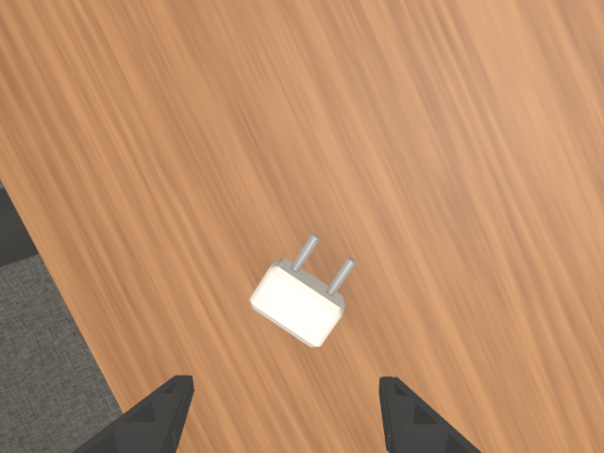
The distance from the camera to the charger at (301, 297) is 229 millimetres.
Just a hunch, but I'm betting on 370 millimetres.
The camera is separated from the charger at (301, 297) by 229 millimetres.
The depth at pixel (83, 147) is 258 millimetres.
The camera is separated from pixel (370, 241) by 242 millimetres.
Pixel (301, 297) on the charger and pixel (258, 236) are 40 millimetres apart.
